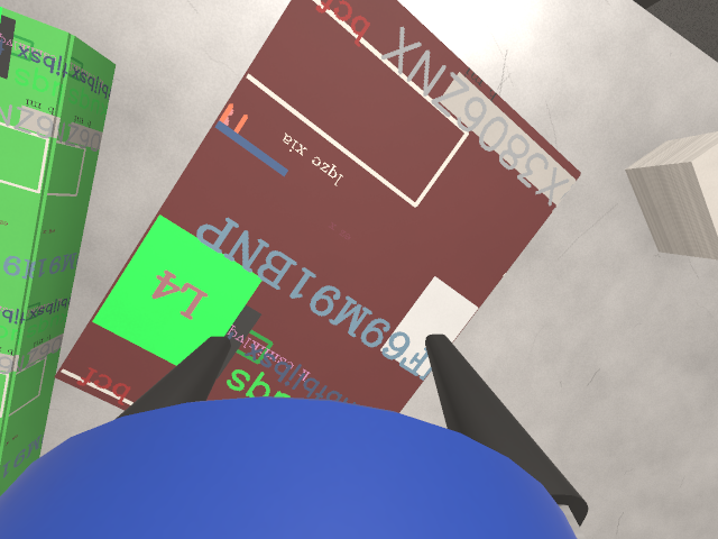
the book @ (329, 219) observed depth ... 0.13 meters
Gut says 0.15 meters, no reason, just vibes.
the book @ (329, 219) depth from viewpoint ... 0.13 meters
